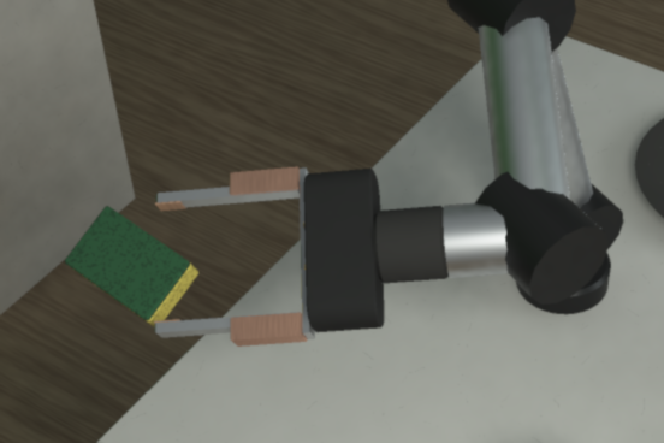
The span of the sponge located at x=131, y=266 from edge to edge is 6 cm.
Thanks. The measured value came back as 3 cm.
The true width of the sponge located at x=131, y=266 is 3 cm.
